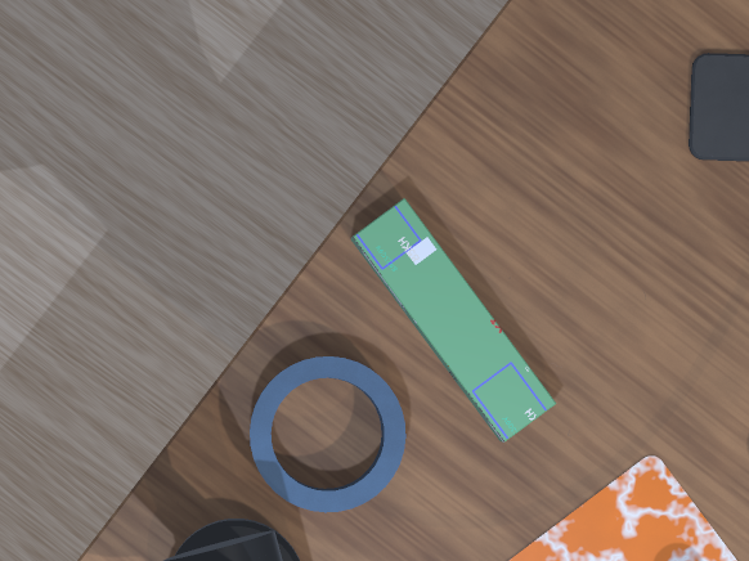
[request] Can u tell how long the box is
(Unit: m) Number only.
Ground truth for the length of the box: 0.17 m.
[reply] 0.17
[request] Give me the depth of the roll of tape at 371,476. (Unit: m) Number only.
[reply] 2.08
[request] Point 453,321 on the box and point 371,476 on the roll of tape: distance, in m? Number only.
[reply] 0.12
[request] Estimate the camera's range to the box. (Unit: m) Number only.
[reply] 2.08
